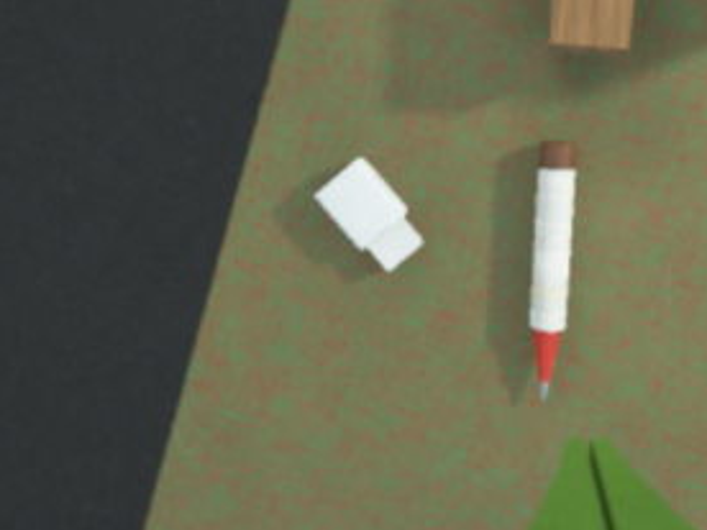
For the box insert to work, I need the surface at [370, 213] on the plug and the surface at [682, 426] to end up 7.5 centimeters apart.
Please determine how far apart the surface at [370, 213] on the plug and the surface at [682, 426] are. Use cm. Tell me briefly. Looks like 20.3 cm.
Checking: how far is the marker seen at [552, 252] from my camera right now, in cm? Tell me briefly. It's 40.2 cm away.
